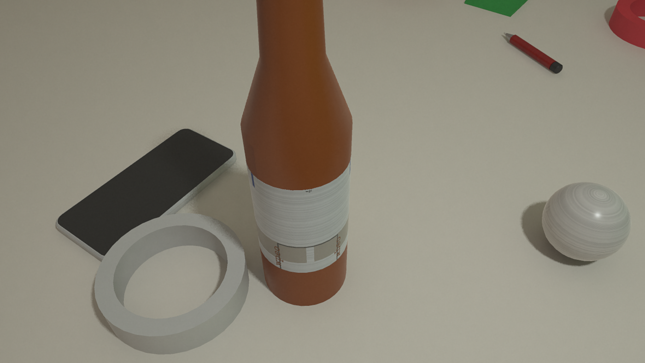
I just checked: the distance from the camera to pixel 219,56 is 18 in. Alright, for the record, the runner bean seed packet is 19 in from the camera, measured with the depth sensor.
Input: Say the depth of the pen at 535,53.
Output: 17.4 in
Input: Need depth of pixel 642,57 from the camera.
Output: 17.7 in
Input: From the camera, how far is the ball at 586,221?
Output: 10.4 in
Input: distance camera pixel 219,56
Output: 18 in
